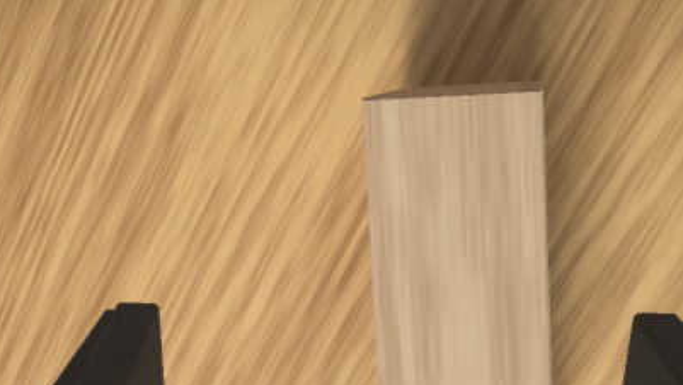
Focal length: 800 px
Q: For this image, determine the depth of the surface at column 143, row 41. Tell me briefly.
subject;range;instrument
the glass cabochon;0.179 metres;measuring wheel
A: Roughly 0.217 metres.
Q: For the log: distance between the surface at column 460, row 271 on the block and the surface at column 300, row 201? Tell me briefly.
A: It comes to 0.069 metres.
